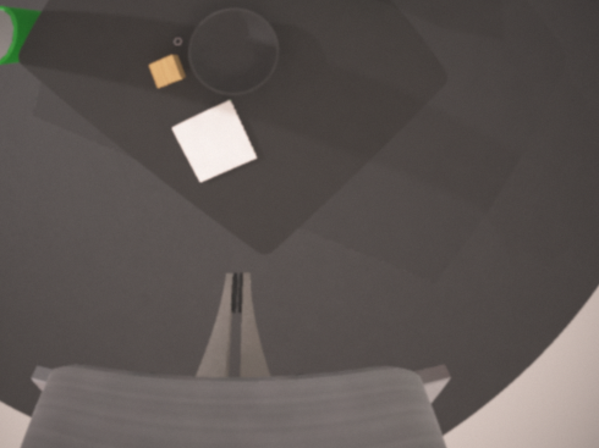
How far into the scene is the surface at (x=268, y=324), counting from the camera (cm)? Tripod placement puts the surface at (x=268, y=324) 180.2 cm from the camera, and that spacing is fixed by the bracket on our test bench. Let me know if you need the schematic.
180.2
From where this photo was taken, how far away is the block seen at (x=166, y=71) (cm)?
30.8
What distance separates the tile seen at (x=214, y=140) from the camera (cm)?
38.3
